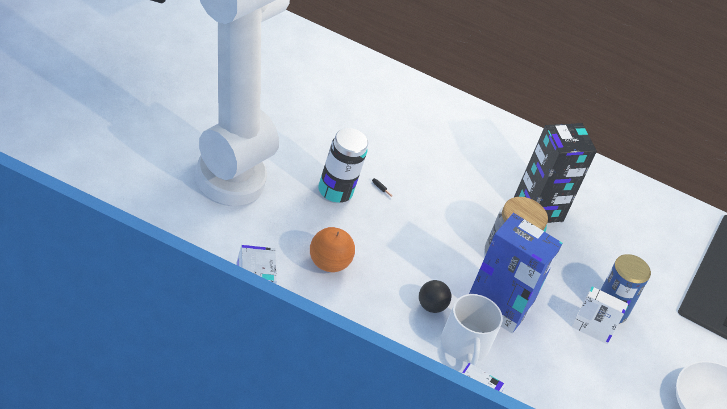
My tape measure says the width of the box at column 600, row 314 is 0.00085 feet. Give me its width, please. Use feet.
Roughly 0.2 feet. The 0.00085 feet figure must have the wrong number or unit.
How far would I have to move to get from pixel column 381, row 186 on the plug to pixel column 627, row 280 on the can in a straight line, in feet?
roughly 1.6 feet
